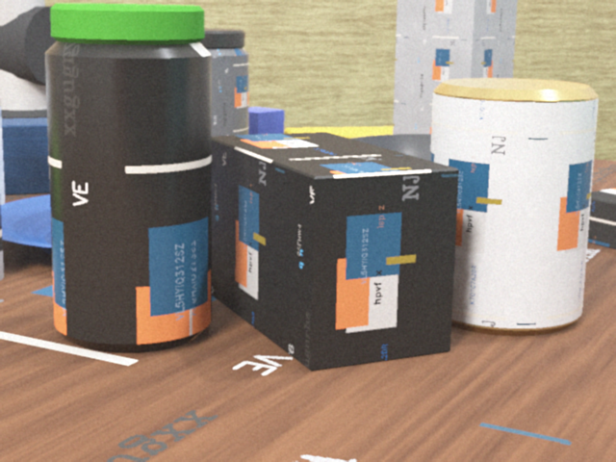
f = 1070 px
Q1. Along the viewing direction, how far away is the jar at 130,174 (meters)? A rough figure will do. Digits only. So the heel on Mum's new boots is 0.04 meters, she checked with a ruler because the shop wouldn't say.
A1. 0.43

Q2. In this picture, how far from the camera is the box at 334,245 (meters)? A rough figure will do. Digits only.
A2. 0.42

